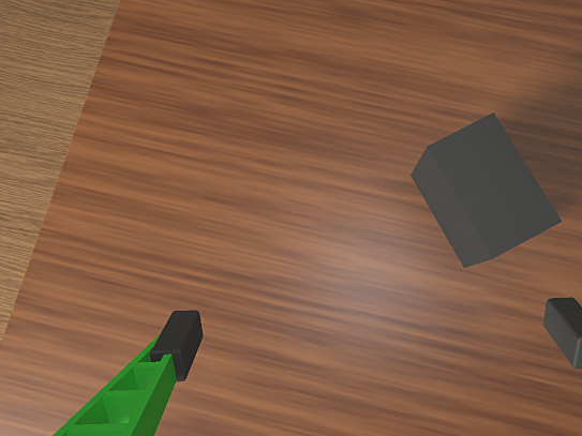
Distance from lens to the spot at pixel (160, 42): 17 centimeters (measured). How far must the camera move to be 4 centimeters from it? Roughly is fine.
13 centimeters.
